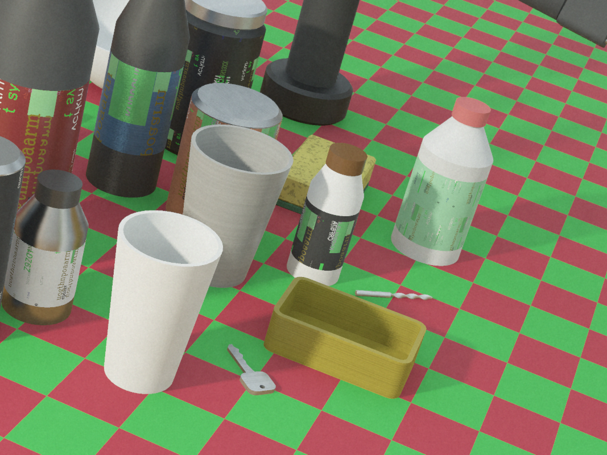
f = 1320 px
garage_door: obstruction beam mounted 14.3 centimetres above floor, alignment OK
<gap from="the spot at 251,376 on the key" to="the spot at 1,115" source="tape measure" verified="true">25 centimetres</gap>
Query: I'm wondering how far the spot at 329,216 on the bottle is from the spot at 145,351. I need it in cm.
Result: 23.1 centimeters.
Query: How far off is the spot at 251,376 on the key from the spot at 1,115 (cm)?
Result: 25 centimeters.
